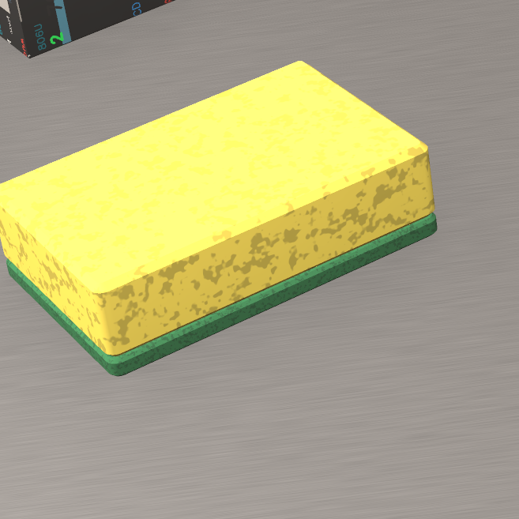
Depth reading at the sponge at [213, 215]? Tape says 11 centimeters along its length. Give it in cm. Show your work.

Physical span: about 11.0 cm (your figure)
Opposite edges: (28, 293), (411, 135)
Span in the image = sqrt((411 - 28)^2 + (293 - 135)^2) = 414 px
Focal length: about 2390 px
Depth = focal length * physical span / span in the image = 2390 * 11.0 / 414 = 63.5 cm
